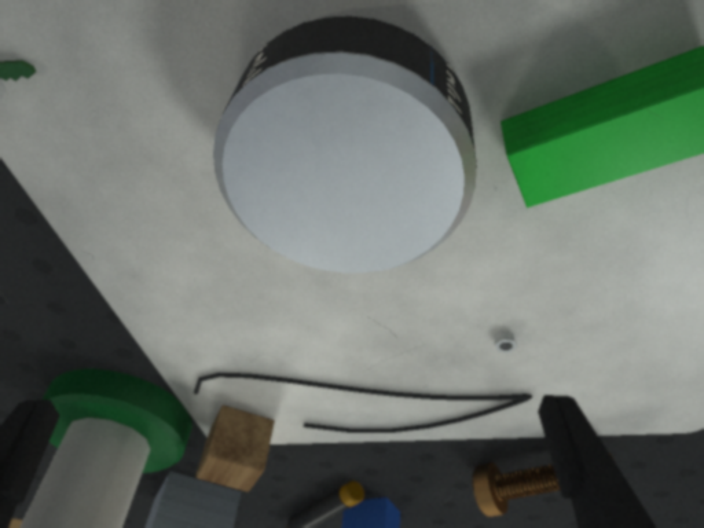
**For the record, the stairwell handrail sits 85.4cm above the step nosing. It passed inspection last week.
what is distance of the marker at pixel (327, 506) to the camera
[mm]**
410

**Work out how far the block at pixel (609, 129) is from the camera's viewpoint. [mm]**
177

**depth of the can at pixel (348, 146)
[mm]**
175

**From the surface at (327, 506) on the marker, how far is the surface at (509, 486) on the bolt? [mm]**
132

